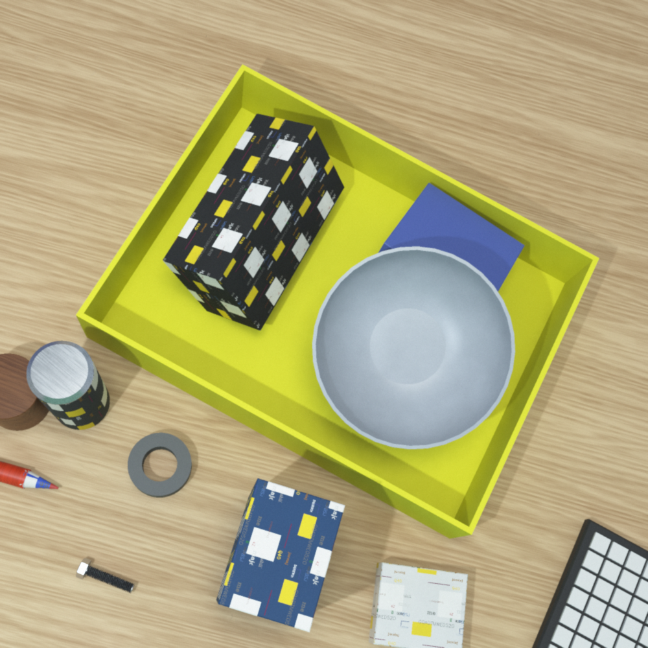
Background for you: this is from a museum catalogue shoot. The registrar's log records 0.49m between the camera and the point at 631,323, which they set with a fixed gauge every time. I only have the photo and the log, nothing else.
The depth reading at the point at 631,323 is 0.49m.
